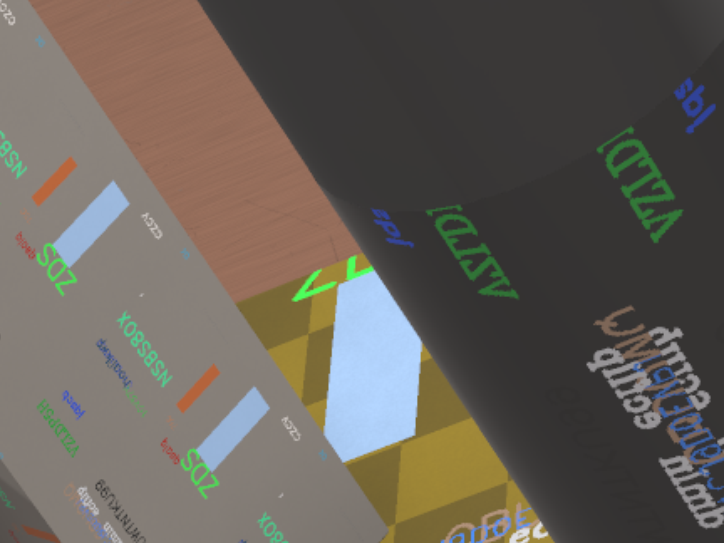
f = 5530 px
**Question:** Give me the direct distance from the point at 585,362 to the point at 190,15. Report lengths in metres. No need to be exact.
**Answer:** 2.19

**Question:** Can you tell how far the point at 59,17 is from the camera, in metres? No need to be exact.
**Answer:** 3.17

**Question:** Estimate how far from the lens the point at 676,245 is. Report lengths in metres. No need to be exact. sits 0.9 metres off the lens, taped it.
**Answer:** 0.9

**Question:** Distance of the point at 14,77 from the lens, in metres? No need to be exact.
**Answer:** 1.04

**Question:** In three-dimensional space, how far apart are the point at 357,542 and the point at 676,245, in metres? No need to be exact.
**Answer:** 0.23

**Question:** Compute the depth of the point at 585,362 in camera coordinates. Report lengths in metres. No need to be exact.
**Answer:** 0.91

